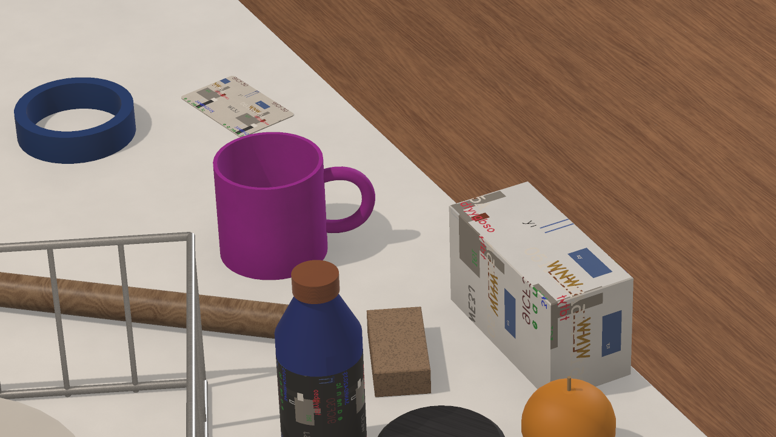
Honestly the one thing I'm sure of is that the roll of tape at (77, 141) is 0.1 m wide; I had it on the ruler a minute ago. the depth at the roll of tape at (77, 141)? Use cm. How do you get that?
Actual size: about 10.0 cm (your figure)
Edges: (15, 126), (134, 114)
Size in the image = sqrt((134 - 15)^2 + (126 - 114)^2) = 120 px
Focal length: about 2500 px
Distance = focal length * actual size / size in the image = 2500 * 10.0 / 120 = 208.3 cm
